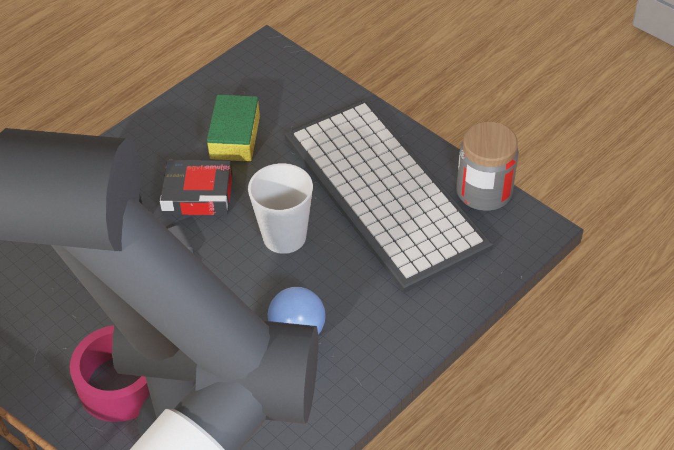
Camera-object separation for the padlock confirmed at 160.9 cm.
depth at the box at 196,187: 144.1 cm
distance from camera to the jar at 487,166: 137.6 cm
